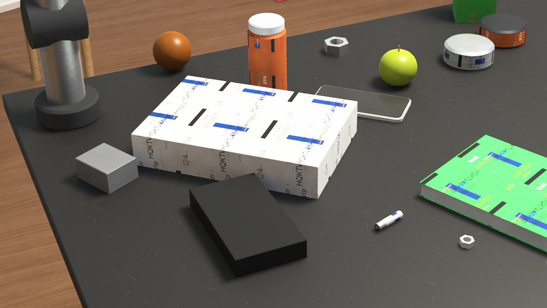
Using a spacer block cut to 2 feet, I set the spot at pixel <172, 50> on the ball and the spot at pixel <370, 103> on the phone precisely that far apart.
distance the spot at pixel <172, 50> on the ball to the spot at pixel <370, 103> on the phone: 2 feet
